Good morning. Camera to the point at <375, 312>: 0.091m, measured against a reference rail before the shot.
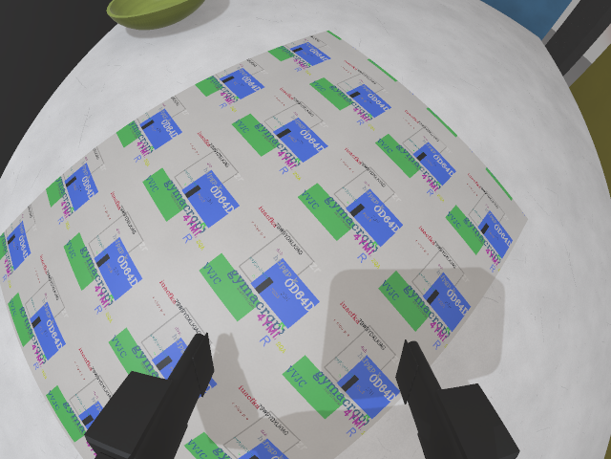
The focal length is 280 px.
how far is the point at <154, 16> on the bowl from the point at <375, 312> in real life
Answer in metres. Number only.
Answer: 0.179
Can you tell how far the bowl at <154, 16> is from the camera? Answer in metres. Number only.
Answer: 0.109
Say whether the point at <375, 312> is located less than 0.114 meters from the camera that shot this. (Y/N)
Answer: Y
